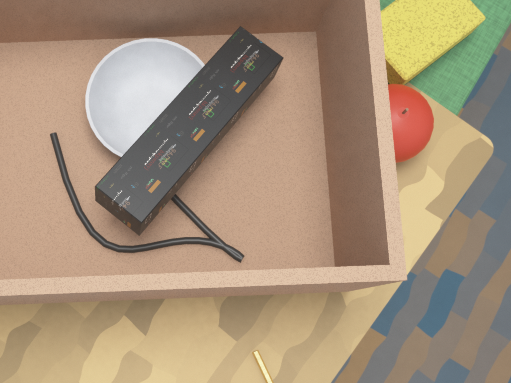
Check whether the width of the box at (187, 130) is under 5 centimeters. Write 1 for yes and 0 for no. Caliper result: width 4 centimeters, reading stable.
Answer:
1
